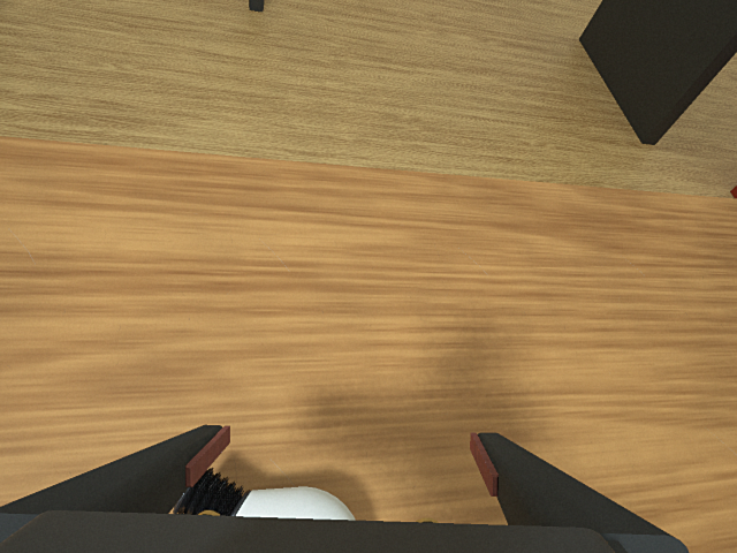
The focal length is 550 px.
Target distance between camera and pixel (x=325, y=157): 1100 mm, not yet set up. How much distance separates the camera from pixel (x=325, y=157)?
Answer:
Around 1405 mm
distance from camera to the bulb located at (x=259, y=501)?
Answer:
Around 245 mm
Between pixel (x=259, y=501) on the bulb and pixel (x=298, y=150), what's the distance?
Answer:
Around 1231 mm
